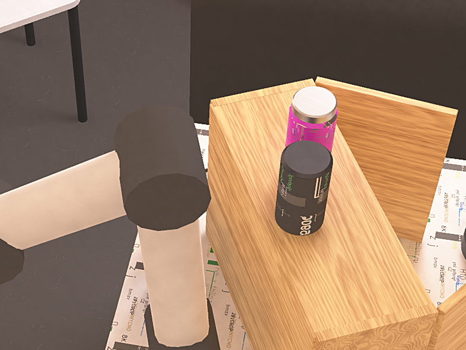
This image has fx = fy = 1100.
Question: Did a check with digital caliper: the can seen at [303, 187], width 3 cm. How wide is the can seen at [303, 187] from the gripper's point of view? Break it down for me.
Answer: Actual size = 3.0 cm, as given
No estimate is needed, so the answer is 3.0 cm.
